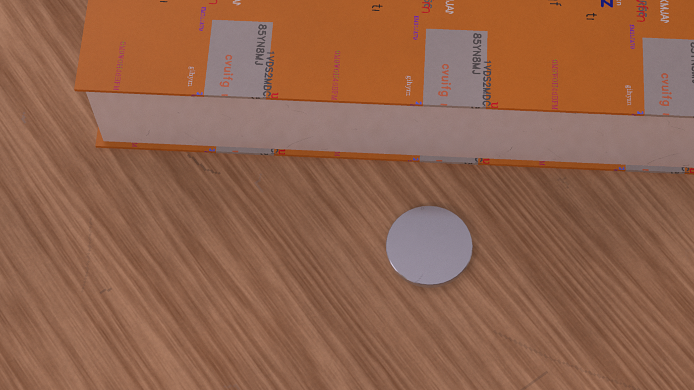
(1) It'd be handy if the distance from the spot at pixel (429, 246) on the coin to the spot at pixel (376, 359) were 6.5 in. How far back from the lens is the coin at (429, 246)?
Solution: around 14.9 in
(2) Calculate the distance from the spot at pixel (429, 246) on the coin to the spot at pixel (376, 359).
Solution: around 1.3 in
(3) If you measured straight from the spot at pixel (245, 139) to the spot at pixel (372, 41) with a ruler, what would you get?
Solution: around 1.7 in
